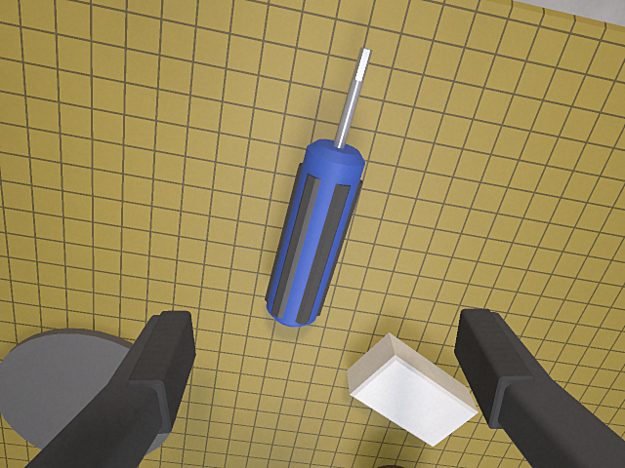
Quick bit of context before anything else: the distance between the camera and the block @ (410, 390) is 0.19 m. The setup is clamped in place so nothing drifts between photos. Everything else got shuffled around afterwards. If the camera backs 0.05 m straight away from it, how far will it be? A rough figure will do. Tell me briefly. That comes to 0.24 m.
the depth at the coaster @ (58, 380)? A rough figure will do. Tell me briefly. The z-distance from the camera to the coaster @ (58, 380) is 0.2 m.
